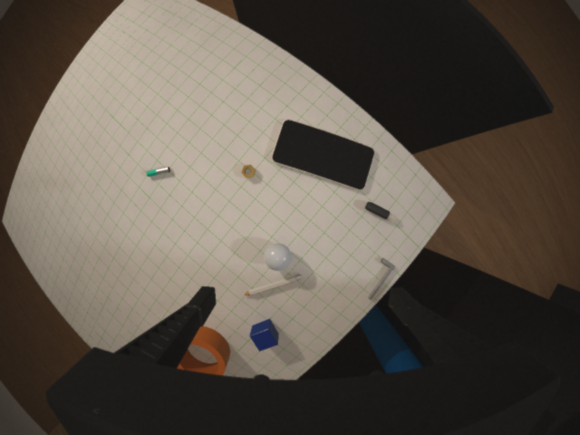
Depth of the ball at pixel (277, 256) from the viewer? 367 mm or so.
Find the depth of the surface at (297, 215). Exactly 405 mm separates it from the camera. Depth: 405 mm.
